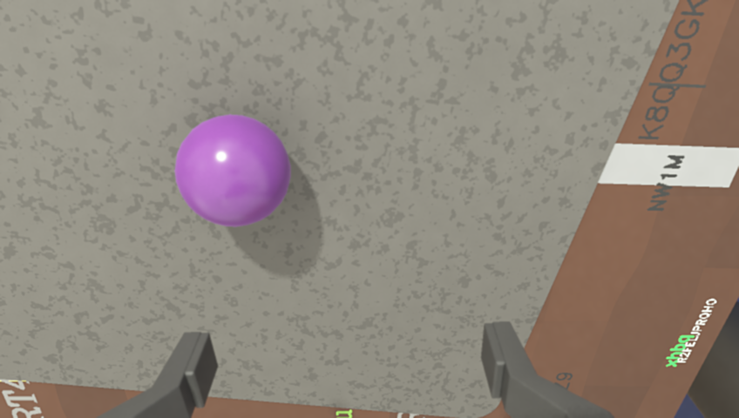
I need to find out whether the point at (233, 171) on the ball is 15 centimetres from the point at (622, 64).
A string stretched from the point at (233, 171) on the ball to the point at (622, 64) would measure 16 centimetres.
